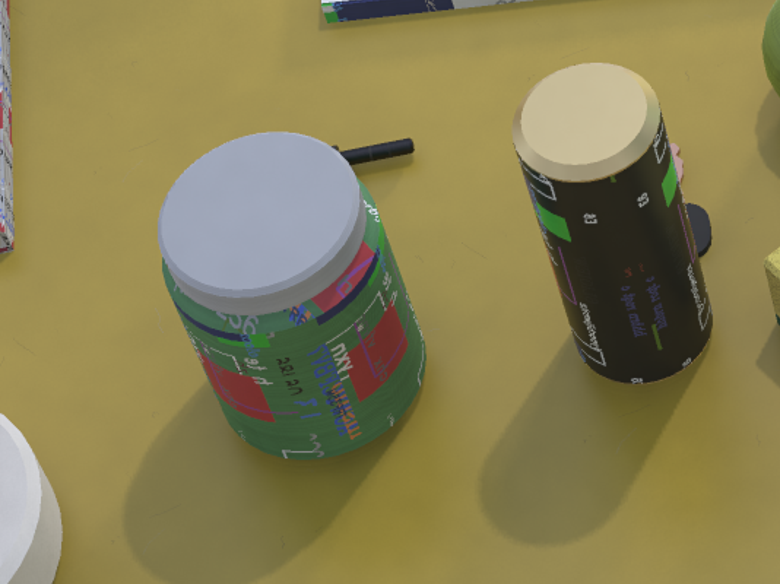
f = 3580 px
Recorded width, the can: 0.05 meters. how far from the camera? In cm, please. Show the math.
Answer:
Real size ≈ 5.0 cm, as given
Opposite edges: (545, 243), (684, 204)
Size in the image = √((684 - 545)² + (243 - 204)²) = 144 px
Distance from the camera = focal length × real size / size in the image = 3580 × 5.0 / 144 = 124.3 cm
